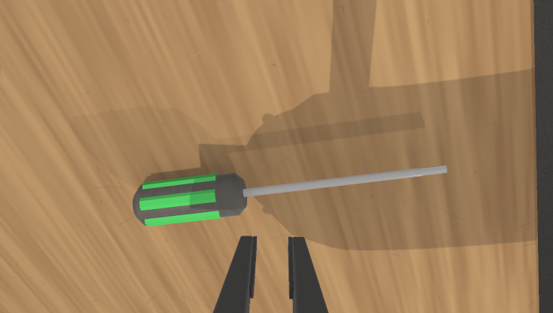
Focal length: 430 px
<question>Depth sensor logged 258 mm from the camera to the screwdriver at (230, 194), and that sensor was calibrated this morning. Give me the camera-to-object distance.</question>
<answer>258 mm.</answer>
